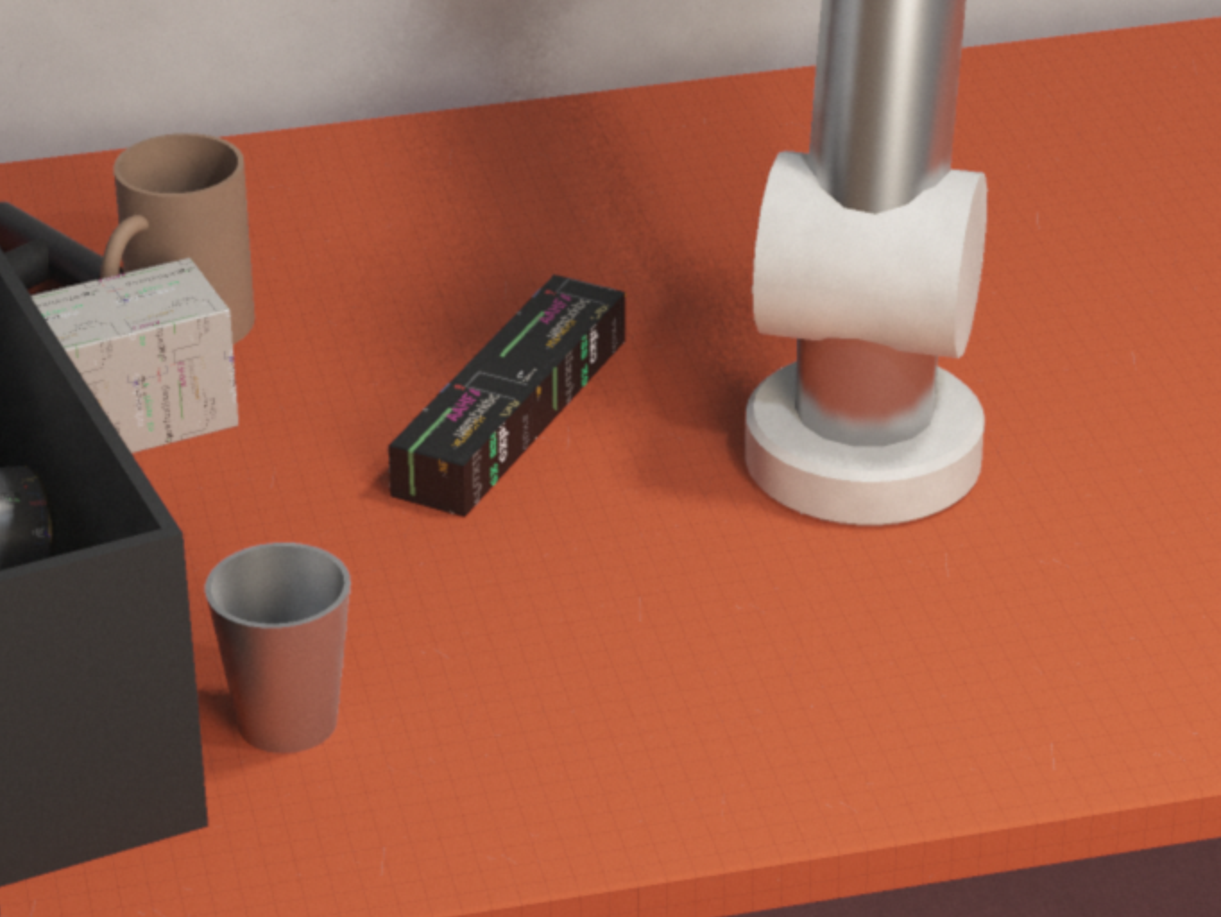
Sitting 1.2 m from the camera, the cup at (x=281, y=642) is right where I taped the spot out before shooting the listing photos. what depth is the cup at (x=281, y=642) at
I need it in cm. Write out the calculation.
Distance from the camera = 120.0 cm (from the question)
Answer: 120.0 cm
